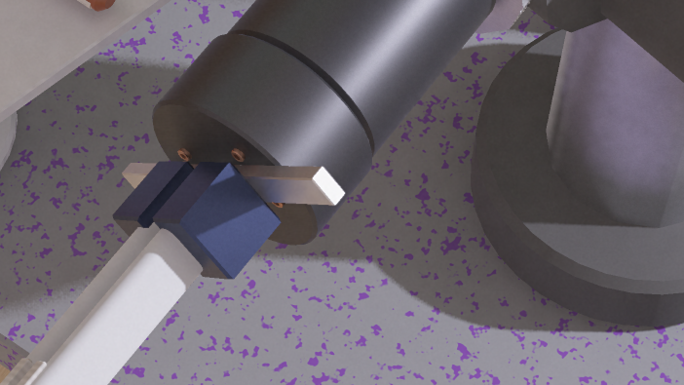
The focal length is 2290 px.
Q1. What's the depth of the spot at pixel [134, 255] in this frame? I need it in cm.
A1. 73.7

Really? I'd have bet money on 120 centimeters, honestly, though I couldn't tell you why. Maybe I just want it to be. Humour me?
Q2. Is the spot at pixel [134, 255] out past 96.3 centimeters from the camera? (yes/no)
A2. No

